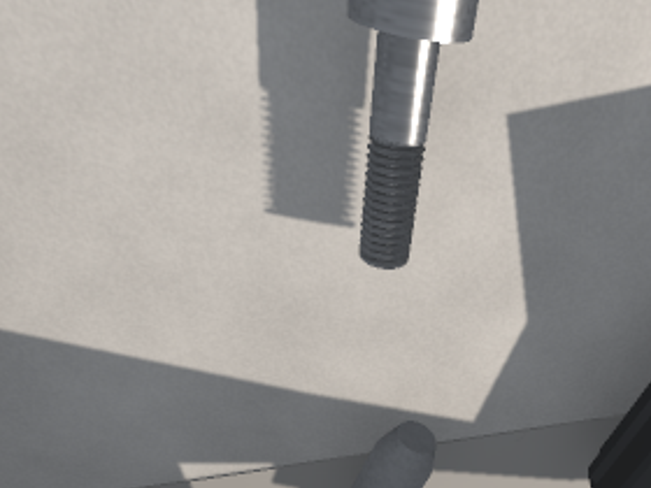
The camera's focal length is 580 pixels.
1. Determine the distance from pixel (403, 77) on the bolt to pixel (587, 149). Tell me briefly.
Around 3 centimetres, point to point.
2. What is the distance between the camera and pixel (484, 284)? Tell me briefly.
Its depth is about 10 centimetres.
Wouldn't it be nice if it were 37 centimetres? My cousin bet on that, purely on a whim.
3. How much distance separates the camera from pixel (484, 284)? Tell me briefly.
Pixel (484, 284) sits about 10 centimetres away.
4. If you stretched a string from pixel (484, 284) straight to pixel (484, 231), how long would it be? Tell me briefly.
About 1 centimetre.
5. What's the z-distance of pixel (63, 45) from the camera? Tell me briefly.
The camera is 9 centimetres from pixel (63, 45).
